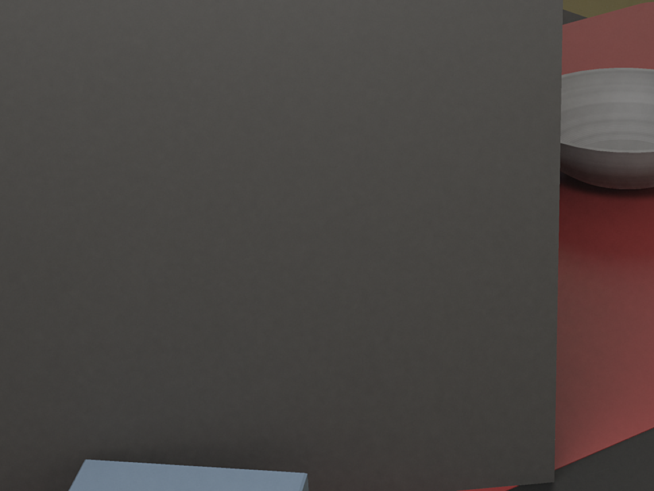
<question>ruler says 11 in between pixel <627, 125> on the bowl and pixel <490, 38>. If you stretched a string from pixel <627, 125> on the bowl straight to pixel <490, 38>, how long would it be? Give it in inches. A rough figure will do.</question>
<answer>11</answer>
